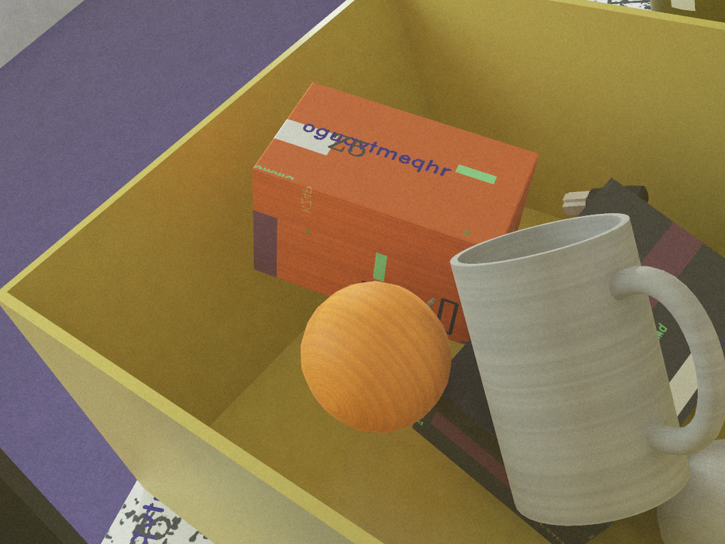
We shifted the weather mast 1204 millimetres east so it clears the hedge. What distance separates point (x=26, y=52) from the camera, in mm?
Approximately 3022 millimetres.
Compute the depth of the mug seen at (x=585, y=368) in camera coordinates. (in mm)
I'd estimate 358 millimetres.
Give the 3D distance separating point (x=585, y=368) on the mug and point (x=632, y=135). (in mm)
I'd say 229 millimetres.
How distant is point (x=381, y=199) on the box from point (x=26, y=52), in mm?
Looks like 2840 millimetres.
